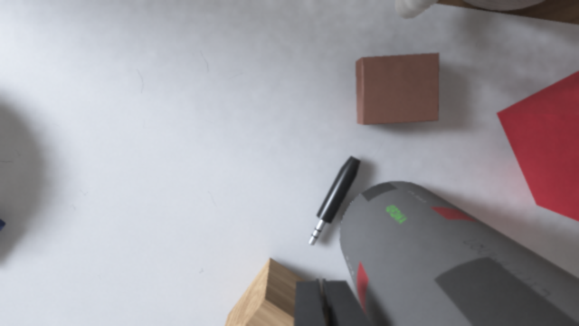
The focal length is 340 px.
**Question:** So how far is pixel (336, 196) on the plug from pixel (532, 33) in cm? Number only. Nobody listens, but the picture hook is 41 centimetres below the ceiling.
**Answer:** 11

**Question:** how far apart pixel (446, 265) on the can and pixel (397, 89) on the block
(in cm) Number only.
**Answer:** 8

